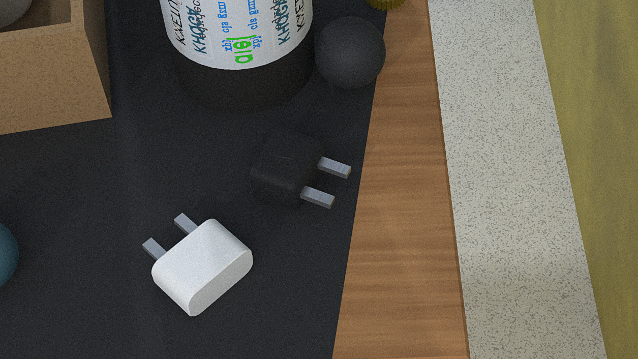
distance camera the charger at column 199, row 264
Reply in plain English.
It's 0.503 m away.
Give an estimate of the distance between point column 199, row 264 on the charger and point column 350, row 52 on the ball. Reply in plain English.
About 0.154 m.
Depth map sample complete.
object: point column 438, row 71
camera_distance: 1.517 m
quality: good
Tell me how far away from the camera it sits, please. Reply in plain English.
It's 1.517 m, as stated.
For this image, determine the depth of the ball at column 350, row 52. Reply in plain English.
That's 0.565 m.
